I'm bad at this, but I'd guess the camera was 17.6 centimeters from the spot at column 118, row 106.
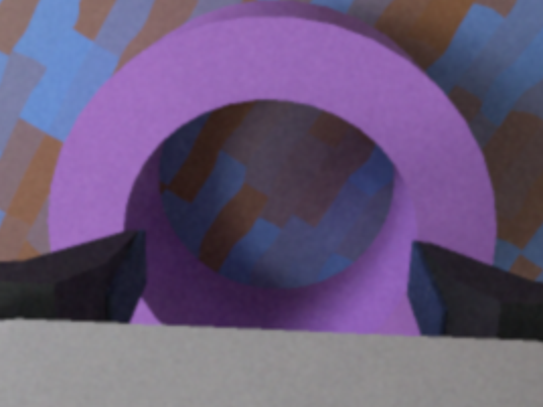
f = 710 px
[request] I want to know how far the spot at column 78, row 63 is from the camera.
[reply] ~21.8 centimeters
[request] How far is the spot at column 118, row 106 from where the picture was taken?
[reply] ~17.3 centimeters
